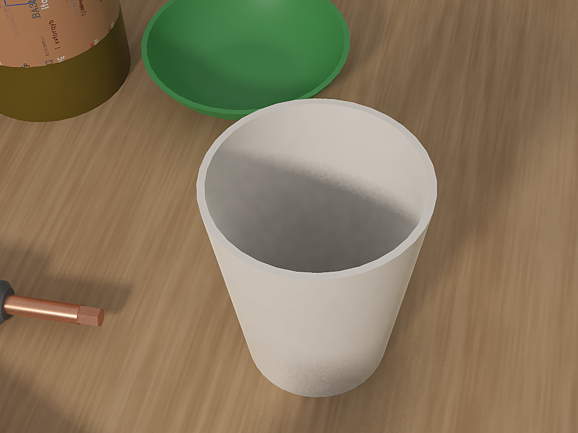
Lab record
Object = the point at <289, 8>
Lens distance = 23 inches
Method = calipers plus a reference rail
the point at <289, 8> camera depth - 23 inches
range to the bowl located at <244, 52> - 22.9 inches
